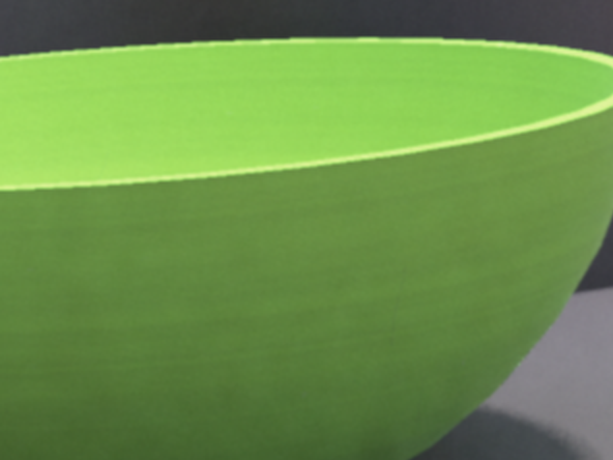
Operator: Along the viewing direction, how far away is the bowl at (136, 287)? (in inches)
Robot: 19.7 inches
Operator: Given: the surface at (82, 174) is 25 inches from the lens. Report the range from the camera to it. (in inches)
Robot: 25 inches
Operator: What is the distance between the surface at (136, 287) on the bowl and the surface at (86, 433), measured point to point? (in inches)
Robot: 1 inch
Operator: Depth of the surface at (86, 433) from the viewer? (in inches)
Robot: 20.3 inches
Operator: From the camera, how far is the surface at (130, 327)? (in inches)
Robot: 19.8 inches
